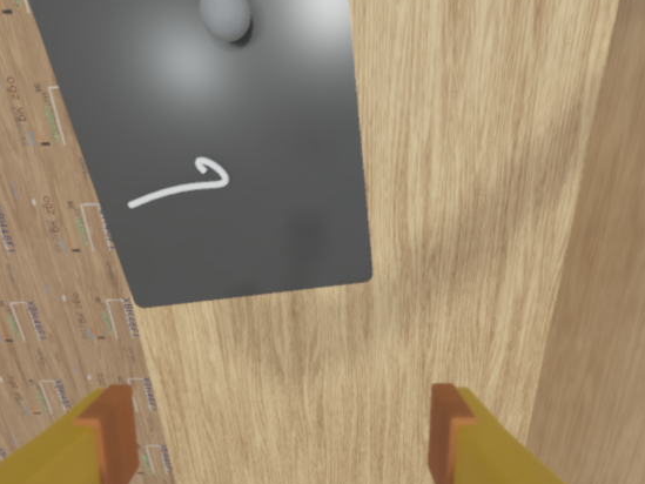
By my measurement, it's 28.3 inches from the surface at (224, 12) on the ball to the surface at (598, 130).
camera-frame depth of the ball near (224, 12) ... 14.9 inches
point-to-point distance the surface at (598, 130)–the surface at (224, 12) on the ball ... 28.3 inches
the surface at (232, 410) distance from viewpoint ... 24.4 inches
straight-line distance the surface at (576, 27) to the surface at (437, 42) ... 6.1 inches
